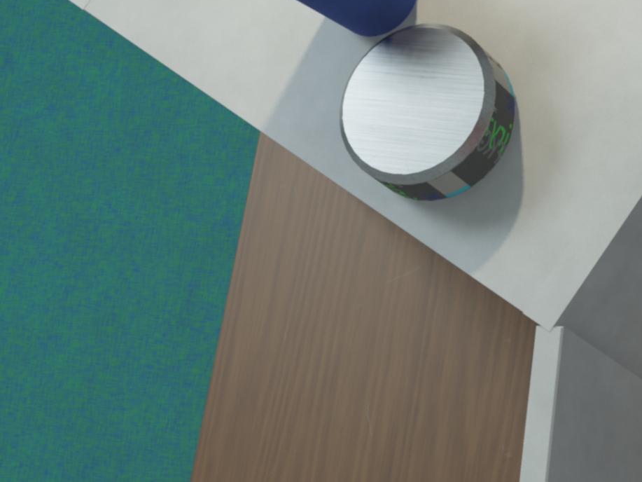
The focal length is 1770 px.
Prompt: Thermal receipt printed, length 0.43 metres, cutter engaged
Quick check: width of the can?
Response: 0.087 metres

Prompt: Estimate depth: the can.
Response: 0.868 metres

